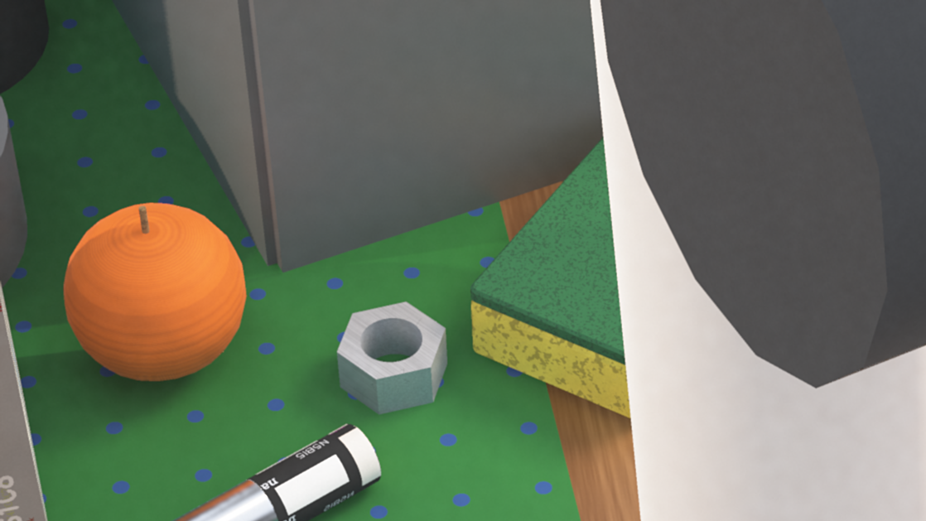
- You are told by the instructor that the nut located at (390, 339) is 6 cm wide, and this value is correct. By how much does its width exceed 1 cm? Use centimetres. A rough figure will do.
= 5
